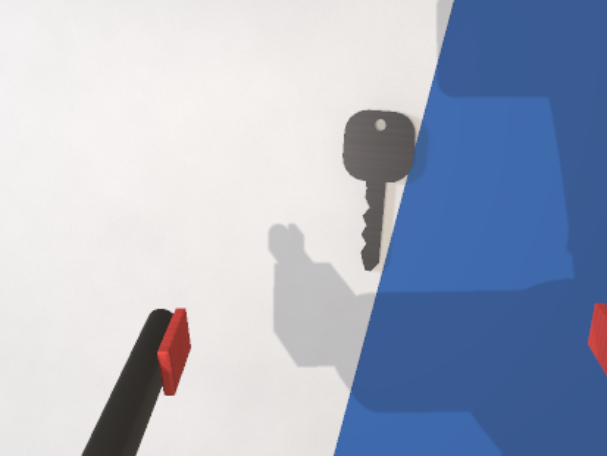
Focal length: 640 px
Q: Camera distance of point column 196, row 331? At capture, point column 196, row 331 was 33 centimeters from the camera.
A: 33 centimeters
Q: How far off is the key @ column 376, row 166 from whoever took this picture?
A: 30.6 centimeters
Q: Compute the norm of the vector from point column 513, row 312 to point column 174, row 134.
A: 19.2 centimeters
